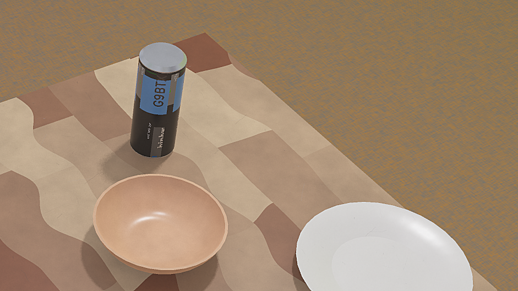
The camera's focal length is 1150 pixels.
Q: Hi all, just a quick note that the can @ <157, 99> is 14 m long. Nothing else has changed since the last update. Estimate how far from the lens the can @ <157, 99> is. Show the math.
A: 14 m can't be right, so I'll go by the picture.
Real span ≈ 13.9 cm
Edge pixels: (151, 158), (164, 43)
Span in the image = √((164 − 151)² + (158 − 43)²) = 116 px
Distance = focal length × real span / span in the image = 1150 × 13.9 / 116 = 137.8 cm
